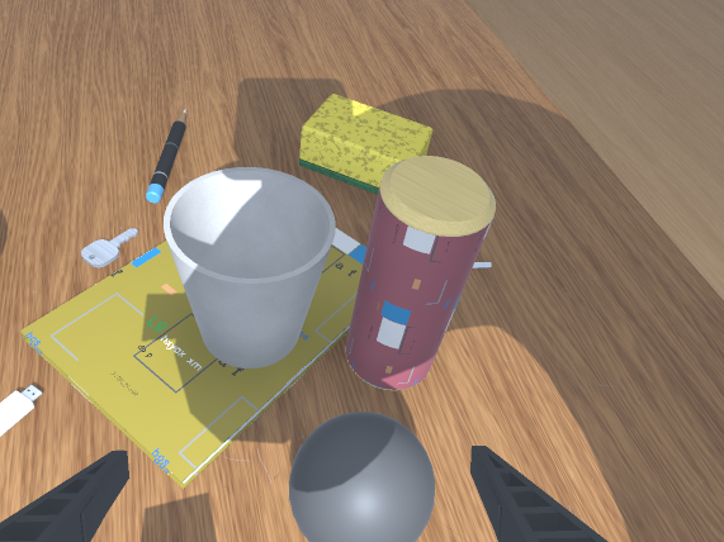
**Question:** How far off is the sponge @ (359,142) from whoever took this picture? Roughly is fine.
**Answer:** The camera is 44 cm from the sponge @ (359,142).

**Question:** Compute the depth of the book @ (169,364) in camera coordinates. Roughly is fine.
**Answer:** Close to 32 cm.

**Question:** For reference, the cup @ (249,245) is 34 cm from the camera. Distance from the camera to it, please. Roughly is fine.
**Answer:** I'll go with the given 34 cm.

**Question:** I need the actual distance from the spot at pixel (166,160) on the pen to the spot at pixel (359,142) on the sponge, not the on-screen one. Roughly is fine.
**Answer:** 15 cm

